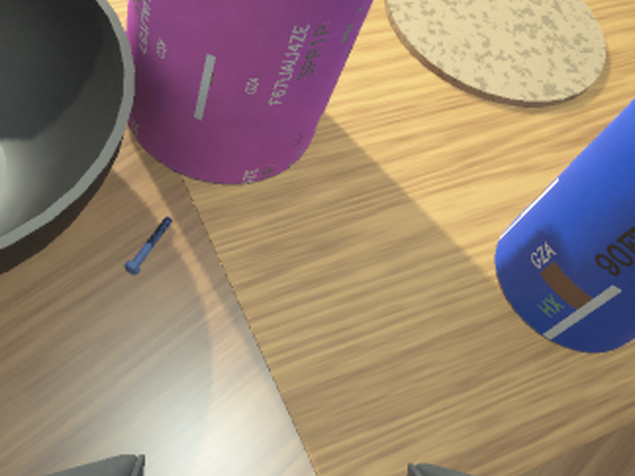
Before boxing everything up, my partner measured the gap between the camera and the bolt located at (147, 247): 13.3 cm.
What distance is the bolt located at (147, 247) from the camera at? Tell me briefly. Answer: No need to estimate: it's 13.3 cm.
